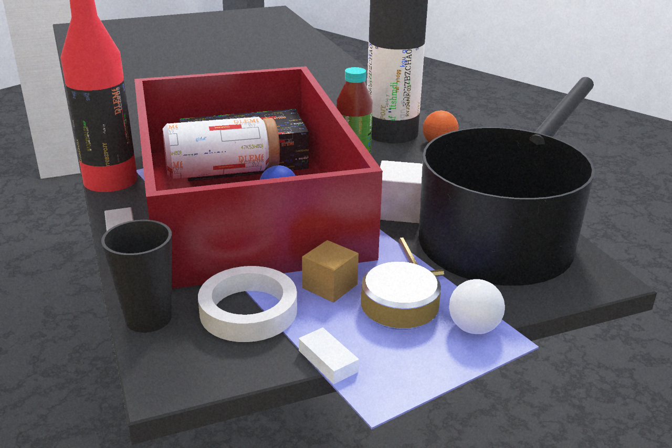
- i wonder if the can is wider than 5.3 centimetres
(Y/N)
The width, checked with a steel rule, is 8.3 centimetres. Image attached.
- Y
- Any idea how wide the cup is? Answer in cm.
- 5.8 centimetres wide.
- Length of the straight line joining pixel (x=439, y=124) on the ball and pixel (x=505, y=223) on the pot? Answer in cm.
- 37.9 centimetres
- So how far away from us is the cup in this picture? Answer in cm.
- The camera is 72.4 centimetres from the cup.
